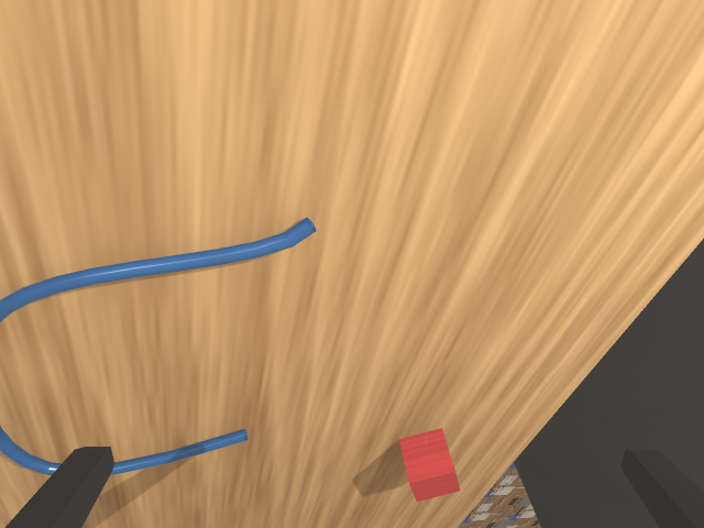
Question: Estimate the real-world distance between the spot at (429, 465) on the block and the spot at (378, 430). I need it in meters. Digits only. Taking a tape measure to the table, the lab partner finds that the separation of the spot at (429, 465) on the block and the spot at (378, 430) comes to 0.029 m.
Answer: 0.029

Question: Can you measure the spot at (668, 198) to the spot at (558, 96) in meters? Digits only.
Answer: 0.063

